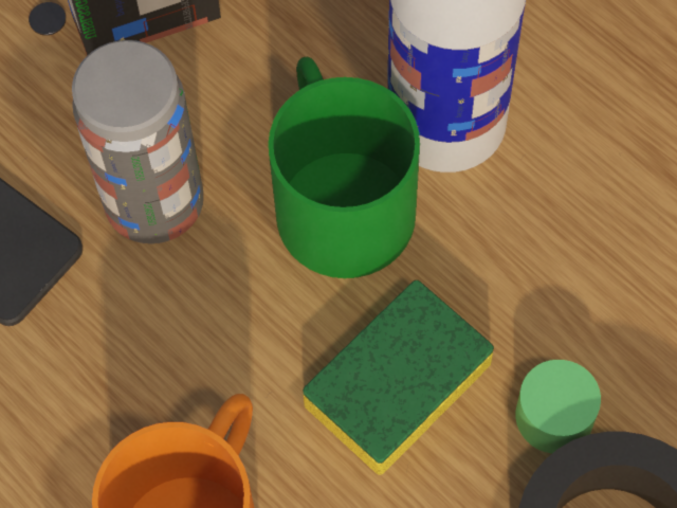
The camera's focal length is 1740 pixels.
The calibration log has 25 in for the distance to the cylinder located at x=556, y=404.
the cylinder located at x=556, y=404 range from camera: 25 in
